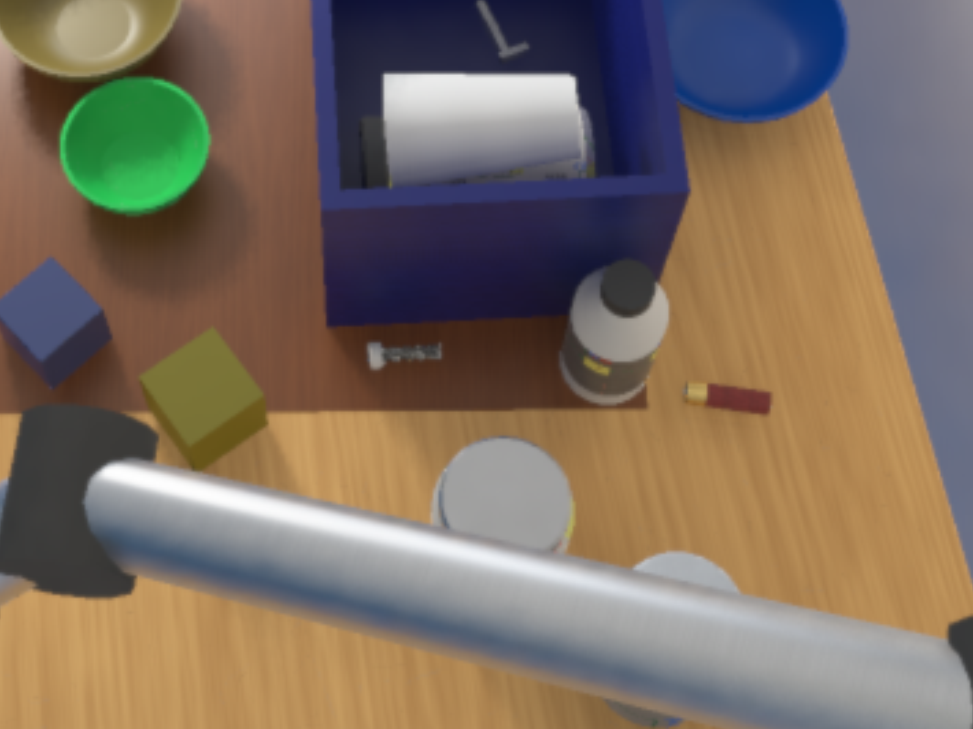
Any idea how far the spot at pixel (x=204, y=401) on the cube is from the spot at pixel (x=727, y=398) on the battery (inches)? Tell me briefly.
Around 12.3 inches, point to point.
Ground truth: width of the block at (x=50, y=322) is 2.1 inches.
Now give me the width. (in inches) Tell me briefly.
2.1 inches, going by the figure you gave.
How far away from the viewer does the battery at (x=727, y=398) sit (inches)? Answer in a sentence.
It's 44 inches away.
